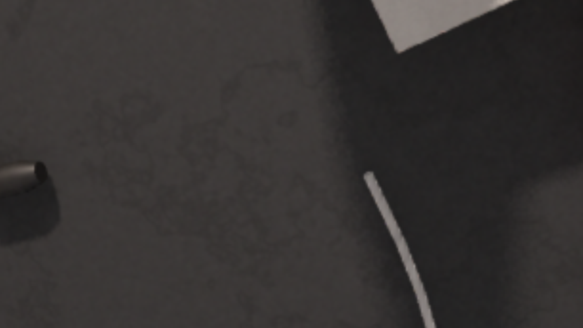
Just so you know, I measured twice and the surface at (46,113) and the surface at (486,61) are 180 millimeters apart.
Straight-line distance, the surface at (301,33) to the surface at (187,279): 124 millimeters.
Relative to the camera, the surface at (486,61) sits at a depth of 264 millimeters.
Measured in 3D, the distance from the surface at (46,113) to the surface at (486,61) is 180 millimeters.
